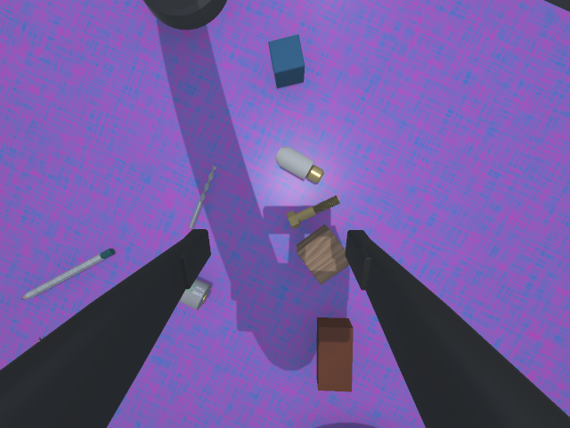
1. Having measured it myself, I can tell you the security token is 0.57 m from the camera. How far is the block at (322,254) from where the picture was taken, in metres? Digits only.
0.192
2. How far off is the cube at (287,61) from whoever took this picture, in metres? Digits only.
0.191
